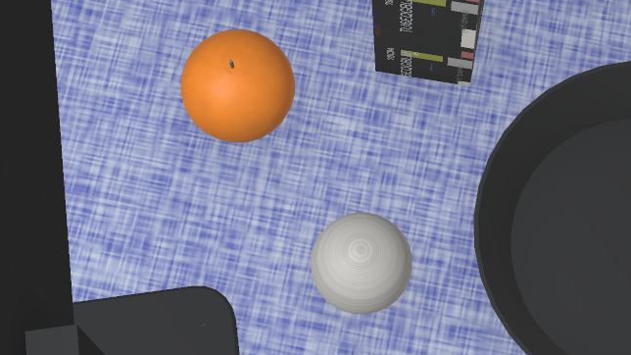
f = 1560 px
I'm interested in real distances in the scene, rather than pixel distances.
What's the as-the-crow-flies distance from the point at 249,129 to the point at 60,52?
16.6 cm

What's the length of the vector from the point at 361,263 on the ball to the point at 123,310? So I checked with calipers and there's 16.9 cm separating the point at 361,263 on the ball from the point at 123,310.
16.9 cm

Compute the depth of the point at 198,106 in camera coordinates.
104 cm

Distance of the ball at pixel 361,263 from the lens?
99.2 cm

